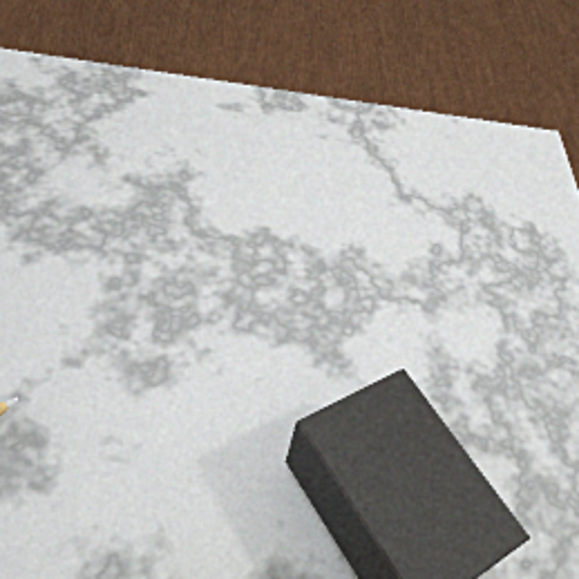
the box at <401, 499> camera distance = 18.6 cm.
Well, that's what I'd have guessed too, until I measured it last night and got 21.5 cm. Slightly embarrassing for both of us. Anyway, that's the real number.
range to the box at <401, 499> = 21.5 cm.
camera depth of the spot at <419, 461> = 22.4 cm.
